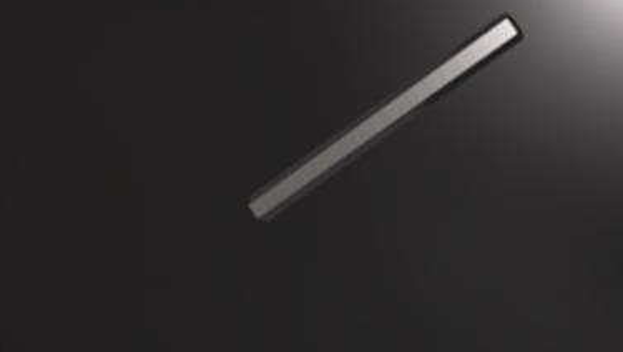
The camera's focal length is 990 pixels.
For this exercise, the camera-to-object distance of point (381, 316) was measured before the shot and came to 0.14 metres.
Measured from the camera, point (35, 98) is 0.153 metres away.
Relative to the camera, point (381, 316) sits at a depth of 0.14 metres.
